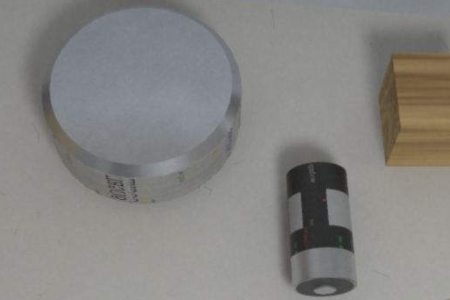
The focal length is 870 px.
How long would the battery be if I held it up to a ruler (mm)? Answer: 54 millimeters.
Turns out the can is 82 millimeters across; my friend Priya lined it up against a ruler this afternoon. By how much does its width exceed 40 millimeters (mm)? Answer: 42 millimeters.
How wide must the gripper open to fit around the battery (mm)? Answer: 25 millimeters.
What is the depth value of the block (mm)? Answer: 360 millimeters.
